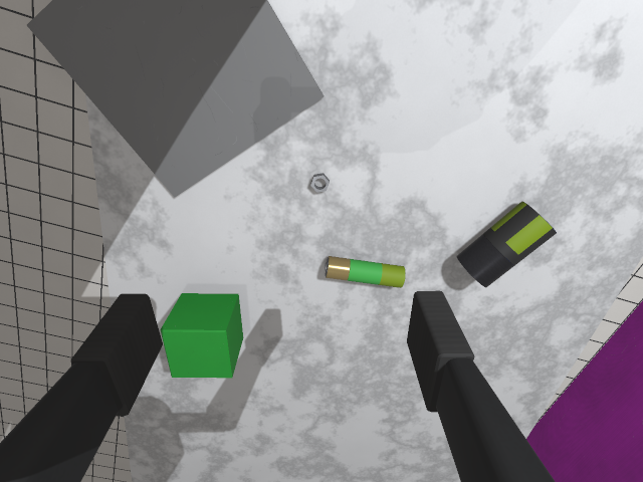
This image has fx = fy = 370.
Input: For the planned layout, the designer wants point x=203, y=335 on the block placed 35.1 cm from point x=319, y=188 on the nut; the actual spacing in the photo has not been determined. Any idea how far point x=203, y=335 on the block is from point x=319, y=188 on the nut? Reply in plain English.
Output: Straight-line distance, point x=203, y=335 on the block to point x=319, y=188 on the nut: 11.3 cm.
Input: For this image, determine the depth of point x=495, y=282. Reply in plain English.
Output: The camera is separated from point x=495, y=282 by 25.1 cm.
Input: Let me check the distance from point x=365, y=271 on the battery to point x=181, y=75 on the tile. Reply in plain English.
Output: From point x=365, y=271 on the battery to point x=181, y=75 on the tile it is 15 cm.
